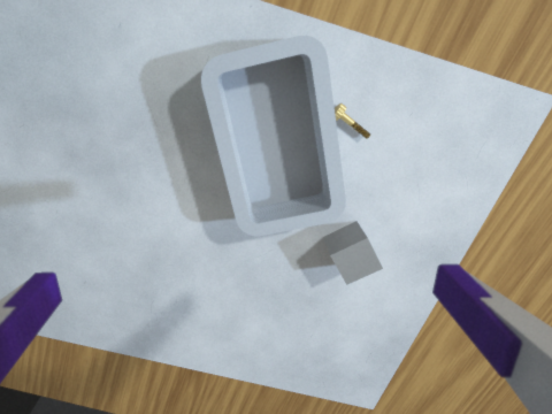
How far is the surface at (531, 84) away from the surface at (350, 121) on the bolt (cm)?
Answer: approx. 10.3cm
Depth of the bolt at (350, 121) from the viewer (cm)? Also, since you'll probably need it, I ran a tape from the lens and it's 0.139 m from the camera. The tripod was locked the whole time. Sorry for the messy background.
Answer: 13.9cm
